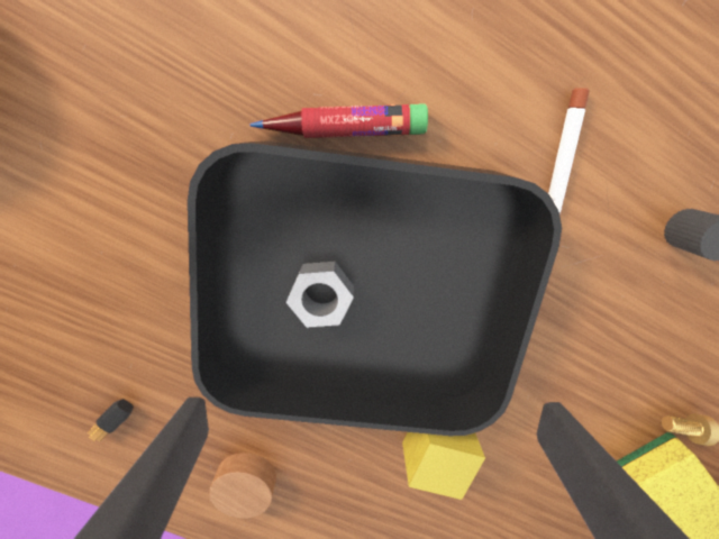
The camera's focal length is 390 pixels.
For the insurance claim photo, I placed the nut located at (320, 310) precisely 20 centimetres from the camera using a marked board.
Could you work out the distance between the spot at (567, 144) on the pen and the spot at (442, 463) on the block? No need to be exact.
Approximately 17 centimetres

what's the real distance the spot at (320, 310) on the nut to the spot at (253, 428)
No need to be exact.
Approximately 10 centimetres

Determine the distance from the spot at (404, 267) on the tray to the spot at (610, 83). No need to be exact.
Approximately 12 centimetres

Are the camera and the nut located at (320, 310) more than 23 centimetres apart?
No

